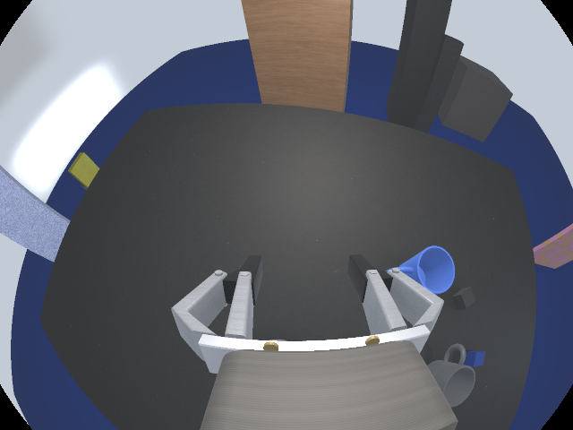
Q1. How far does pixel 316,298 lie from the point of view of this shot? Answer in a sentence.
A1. The camera is 34.4 cm from pixel 316,298.

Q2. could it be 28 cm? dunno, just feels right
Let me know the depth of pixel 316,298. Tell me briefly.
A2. Somewhere near 34.4 cm.

